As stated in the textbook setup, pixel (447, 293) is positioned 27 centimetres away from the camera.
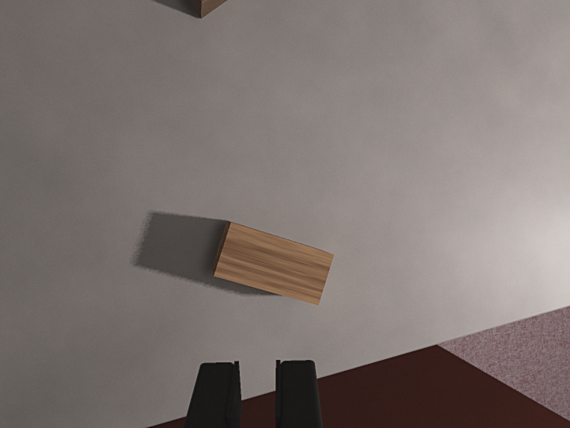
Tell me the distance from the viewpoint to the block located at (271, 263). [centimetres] ~21.9 centimetres
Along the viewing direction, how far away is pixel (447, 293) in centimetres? 27 centimetres
